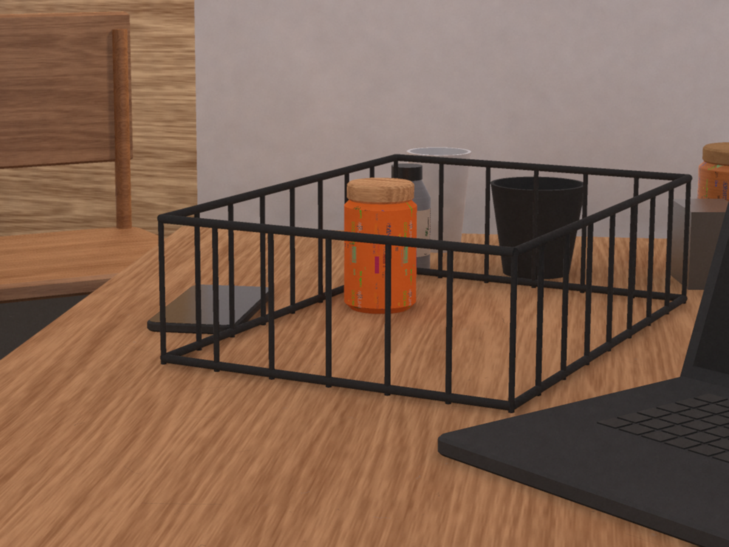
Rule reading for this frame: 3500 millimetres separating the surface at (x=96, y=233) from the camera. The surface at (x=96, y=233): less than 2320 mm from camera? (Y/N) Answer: N
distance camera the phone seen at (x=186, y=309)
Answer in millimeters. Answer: 1646 mm
